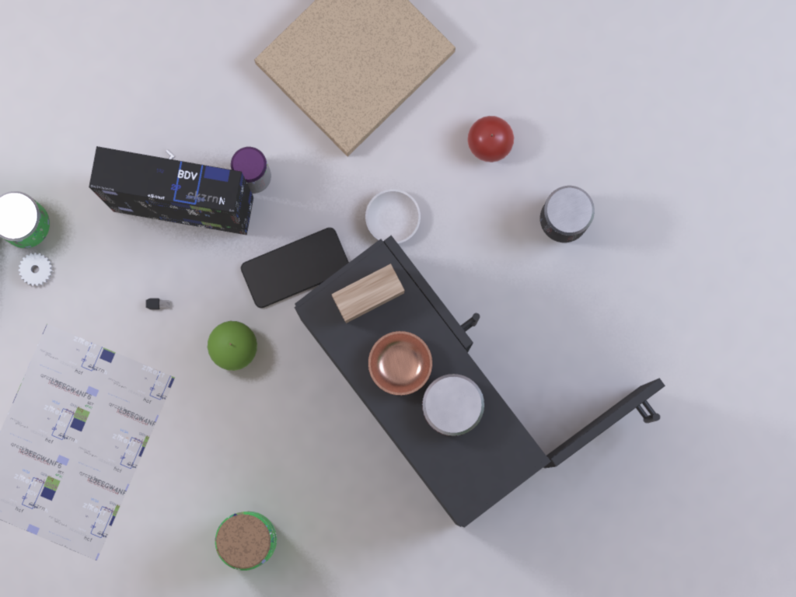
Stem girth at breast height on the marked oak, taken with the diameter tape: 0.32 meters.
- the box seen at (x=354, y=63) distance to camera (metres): 3.5
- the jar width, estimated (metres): 0.09
